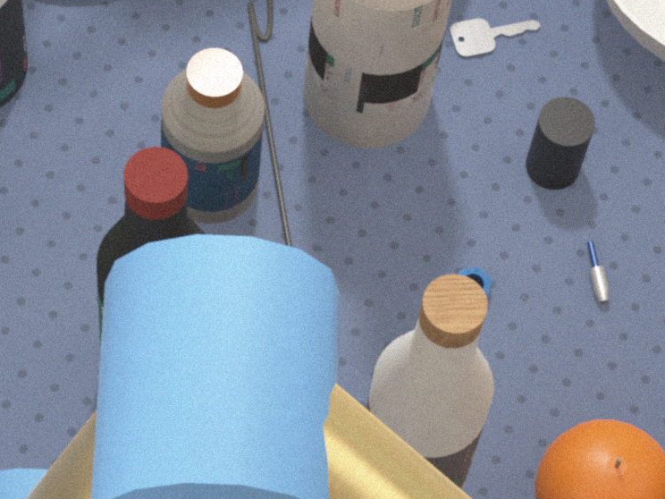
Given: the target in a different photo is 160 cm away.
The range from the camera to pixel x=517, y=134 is 138 cm.
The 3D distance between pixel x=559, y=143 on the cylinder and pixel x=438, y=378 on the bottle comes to 25 cm.
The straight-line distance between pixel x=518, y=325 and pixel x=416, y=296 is 6 cm.
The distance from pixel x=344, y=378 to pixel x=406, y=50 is 19 cm.
